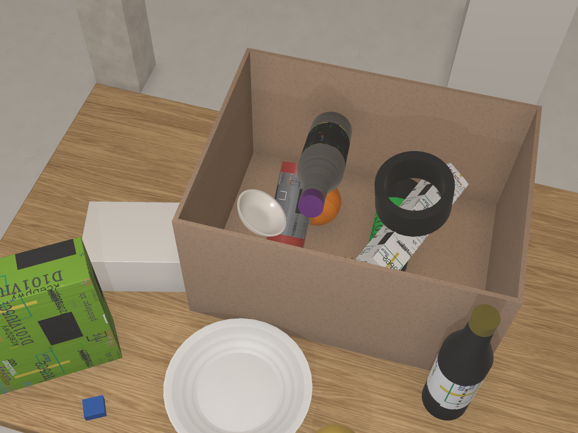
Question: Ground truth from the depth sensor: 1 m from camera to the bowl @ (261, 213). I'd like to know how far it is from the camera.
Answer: 1 m

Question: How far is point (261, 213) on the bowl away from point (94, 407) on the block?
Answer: 0.325 m

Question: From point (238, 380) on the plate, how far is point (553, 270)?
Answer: 0.474 m

